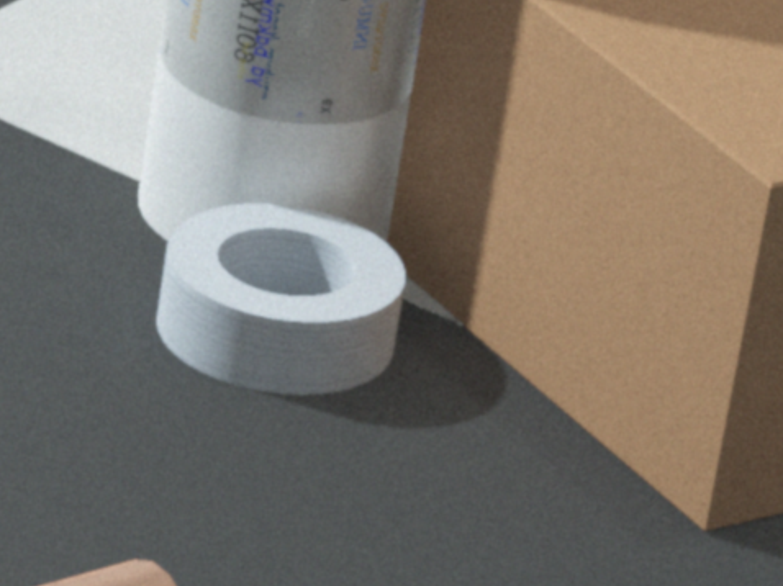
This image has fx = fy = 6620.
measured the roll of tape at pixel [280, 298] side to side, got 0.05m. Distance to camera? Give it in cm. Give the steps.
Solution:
Physical size = 5.0 cm (from the question)
Endpoints: (162, 281), (397, 316)
Size in pixels = sqrt((397 - 162)^2 + (316 - 281)^2) = 238 px
Distance = focal length * physical size / size in pixels = 6620 * 5.0 / 238 = 139.1 cm
